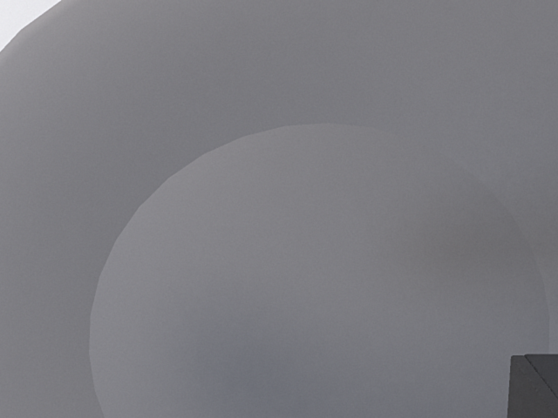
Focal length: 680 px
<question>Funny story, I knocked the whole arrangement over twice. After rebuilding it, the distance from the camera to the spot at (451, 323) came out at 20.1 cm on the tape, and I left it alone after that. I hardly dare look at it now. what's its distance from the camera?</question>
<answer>20.1 cm</answer>
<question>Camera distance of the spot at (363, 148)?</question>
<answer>approximately 18.9 cm</answer>
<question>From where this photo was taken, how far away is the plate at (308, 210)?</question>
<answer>approximately 19.3 cm</answer>
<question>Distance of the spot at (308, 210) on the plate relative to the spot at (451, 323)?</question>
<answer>approximately 5.6 cm</answer>
